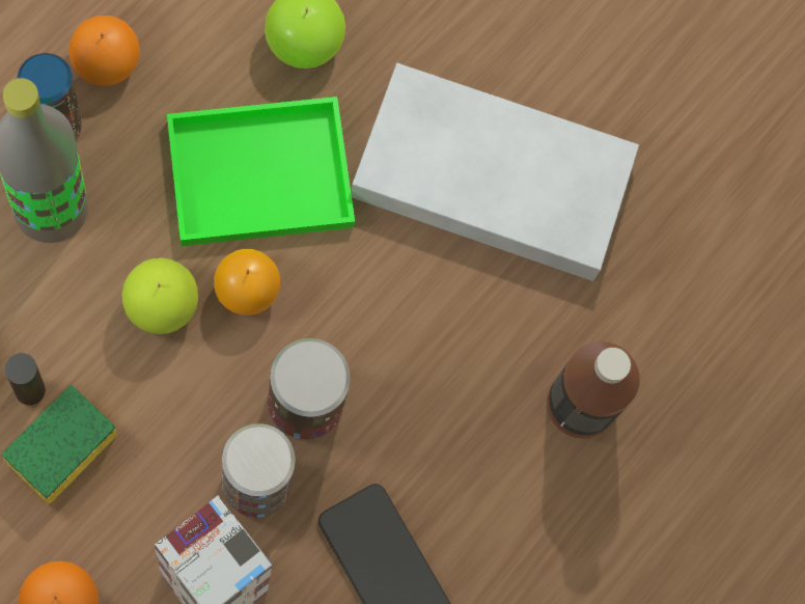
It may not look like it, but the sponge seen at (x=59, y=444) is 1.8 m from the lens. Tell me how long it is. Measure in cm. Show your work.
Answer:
Distance from the camera = 180.0 cm, as given
Endpoints: (24, 480), (96, 408)
Span in the image = √((96 - 24)² + (480 - 408)²) = 102 px
Focal length ≈ 1860 px
Physical span = distance from the camera · span in the image / focal length = 180.0 · 102 / 1860 = 9.9 cm
